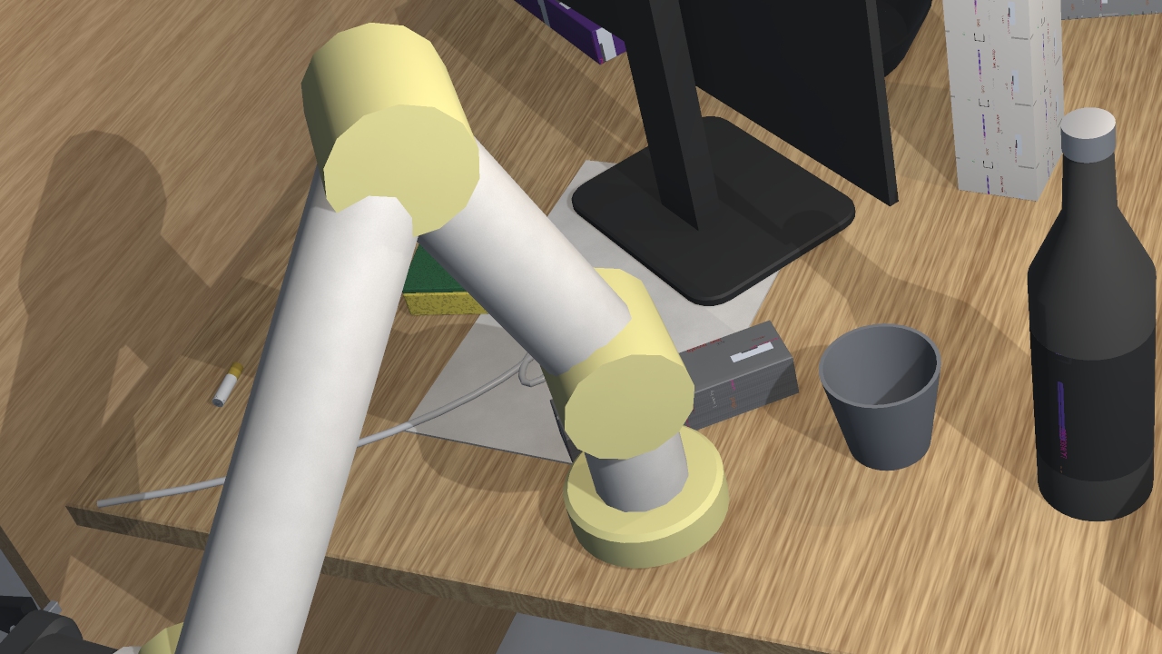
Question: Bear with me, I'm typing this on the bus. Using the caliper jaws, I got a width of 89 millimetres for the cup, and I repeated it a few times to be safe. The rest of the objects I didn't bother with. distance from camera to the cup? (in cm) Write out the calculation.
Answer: Actual size: about 8.9 cm (given)
Edge pixels: (825, 388), (935, 403)
Apparent size = sqrt((935 - 825)^2 + (403 - 388)^2) = 111 px
Focal length: about 1680 px
Distance = focal length * actual size / apparent size = 1680 * 8.9 / 111 = 134.7 cm
